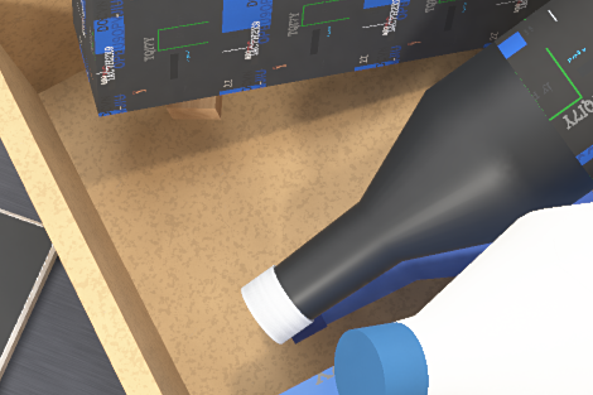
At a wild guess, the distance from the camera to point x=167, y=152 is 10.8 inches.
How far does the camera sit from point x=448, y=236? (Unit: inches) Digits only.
28.3
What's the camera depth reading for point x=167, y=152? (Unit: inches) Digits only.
34.7
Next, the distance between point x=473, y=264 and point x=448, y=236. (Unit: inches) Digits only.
6.2
